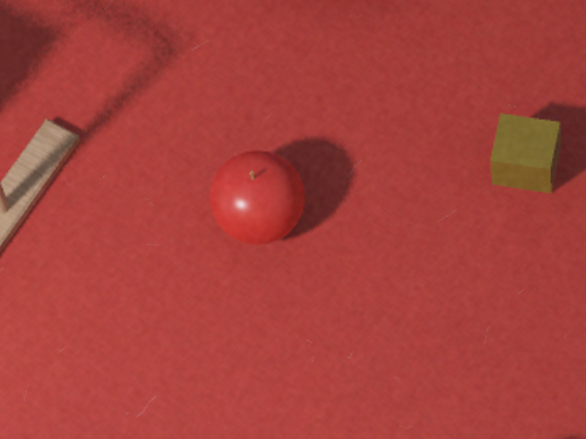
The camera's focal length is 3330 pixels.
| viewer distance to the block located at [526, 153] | 2.46 meters. |
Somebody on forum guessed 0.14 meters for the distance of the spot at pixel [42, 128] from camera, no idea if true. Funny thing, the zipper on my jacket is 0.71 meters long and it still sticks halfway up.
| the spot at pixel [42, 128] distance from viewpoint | 2.54 meters. |
